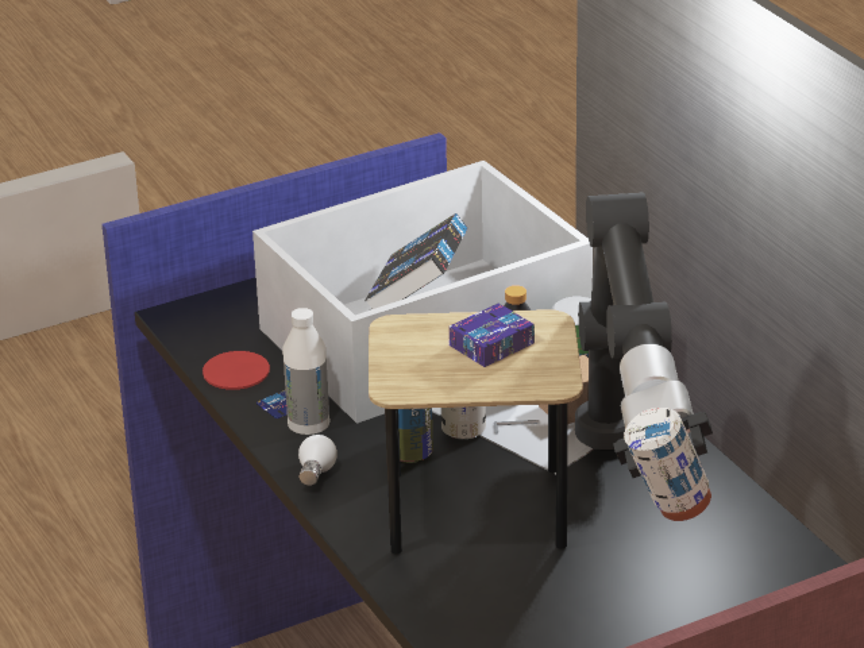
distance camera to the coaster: 356 centimeters
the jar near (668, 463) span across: 7 centimeters
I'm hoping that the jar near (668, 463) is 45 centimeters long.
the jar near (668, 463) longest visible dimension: 14 centimeters
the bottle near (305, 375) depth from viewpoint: 337 centimeters
